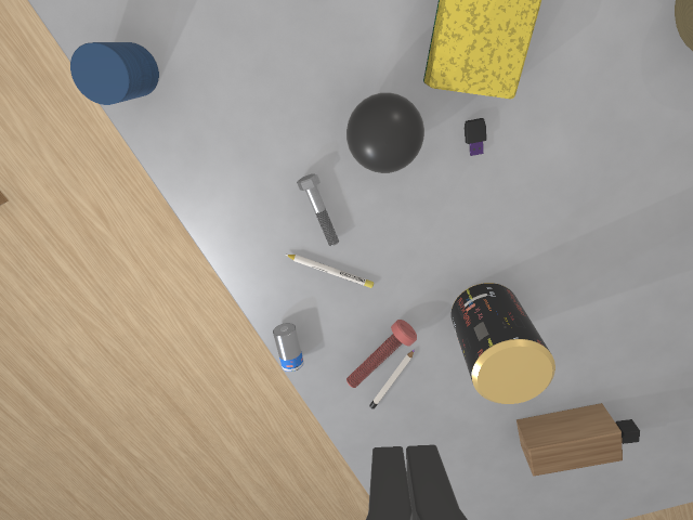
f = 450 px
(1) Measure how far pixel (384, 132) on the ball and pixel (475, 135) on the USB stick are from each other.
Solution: ~105 mm
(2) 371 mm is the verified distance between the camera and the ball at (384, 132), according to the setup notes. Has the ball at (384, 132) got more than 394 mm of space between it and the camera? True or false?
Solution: false
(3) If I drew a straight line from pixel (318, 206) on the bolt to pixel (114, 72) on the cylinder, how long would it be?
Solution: ~209 mm
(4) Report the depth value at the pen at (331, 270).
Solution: ~499 mm
